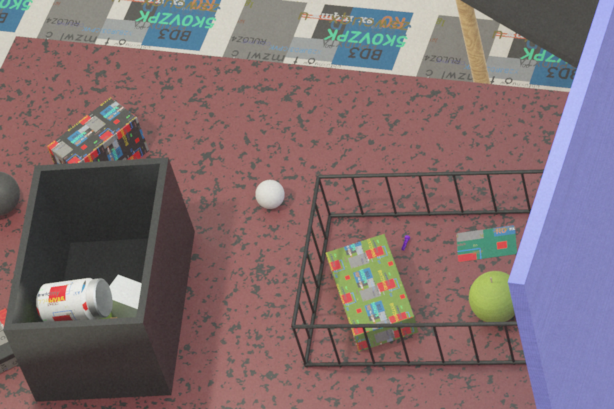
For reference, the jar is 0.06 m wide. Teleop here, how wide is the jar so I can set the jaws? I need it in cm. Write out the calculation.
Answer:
Actual size ≈ 6.0 cm (from the question)
No estimate is needed, so the answer is 6.0 cm.
